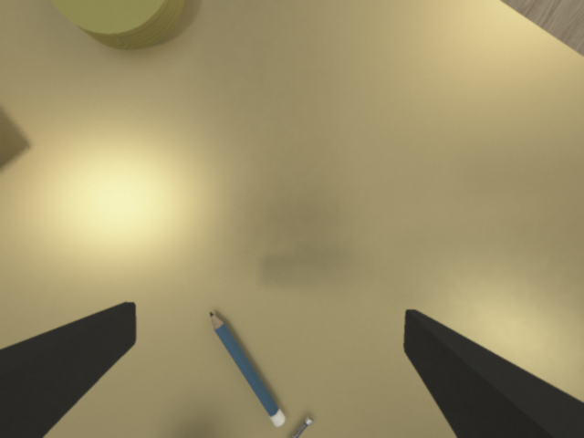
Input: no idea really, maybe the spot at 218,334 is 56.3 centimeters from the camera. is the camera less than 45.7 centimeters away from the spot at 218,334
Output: Yes.
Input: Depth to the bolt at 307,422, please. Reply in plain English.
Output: Roughly 19.8 centimeters from the viewpoint.
